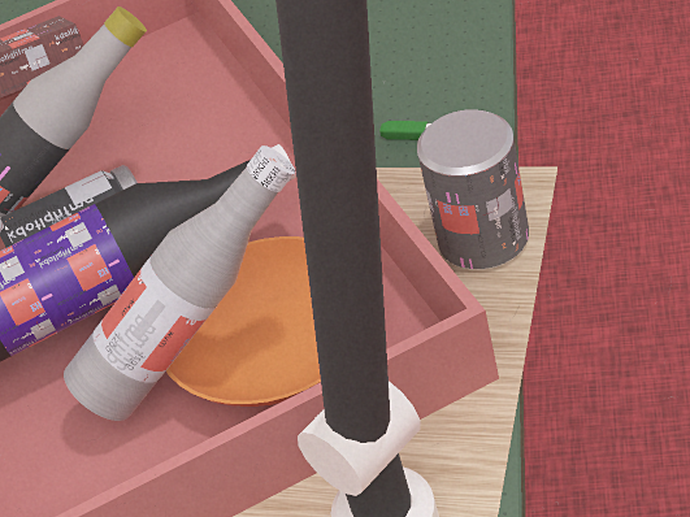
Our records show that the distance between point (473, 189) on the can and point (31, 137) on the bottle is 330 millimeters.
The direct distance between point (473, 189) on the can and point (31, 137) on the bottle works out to 330 millimeters.
